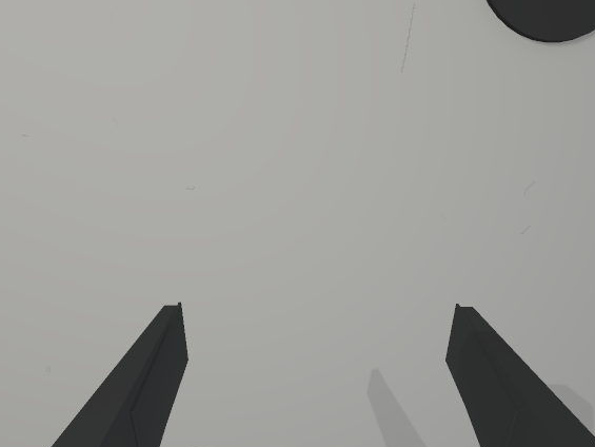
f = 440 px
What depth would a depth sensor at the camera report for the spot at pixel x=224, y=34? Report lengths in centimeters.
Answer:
25.6
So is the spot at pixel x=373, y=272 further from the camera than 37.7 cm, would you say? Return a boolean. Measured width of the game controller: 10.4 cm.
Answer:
False
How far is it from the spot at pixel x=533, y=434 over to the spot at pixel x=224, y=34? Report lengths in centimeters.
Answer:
24.8
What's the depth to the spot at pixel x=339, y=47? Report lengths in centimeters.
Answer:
26.1
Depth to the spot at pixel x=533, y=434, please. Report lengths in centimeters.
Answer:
7.1
